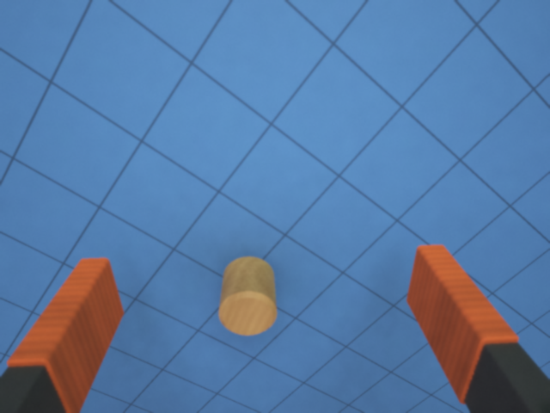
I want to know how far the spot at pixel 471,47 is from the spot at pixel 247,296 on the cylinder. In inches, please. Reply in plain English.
The Euclidean distance from the spot at pixel 247,296 on the cylinder to the spot at pixel 471,47 measures 4 inches.
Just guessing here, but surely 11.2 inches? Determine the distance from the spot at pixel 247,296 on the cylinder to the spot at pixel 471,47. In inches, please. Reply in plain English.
Measured point to point, the spot at pixel 247,296 on the cylinder and the spot at pixel 471,47 are 4 inches apart.
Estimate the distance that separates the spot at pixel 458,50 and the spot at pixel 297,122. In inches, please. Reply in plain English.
Going straight from the spot at pixel 458,50 to the spot at pixel 297,122 covers 2 inches.
